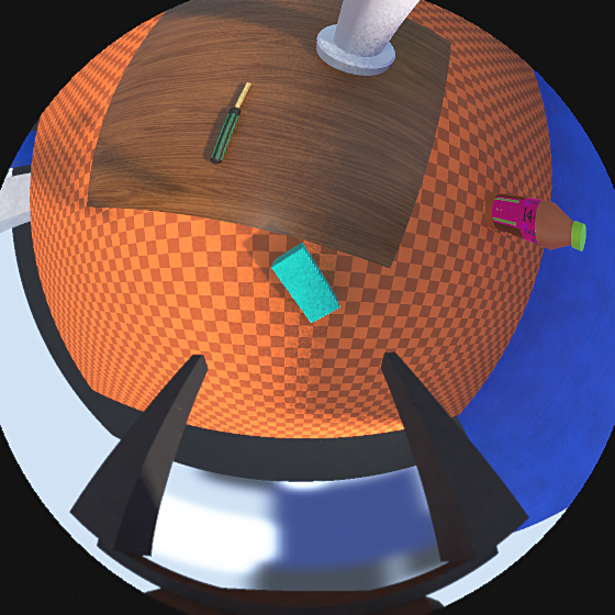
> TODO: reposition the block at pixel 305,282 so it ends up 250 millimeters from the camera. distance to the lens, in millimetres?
201 millimeters
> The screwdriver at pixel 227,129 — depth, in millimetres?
137 millimeters
